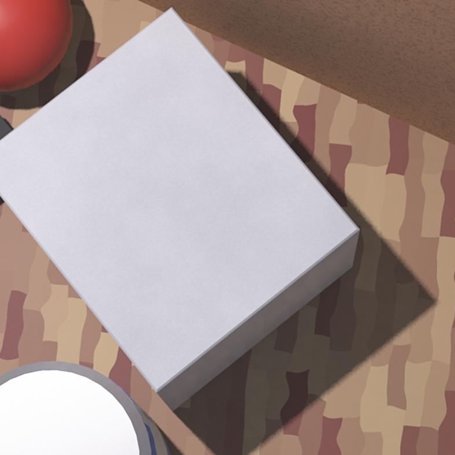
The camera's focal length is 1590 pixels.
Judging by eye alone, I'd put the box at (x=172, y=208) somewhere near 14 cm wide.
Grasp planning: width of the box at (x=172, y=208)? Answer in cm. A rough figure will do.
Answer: 10 cm
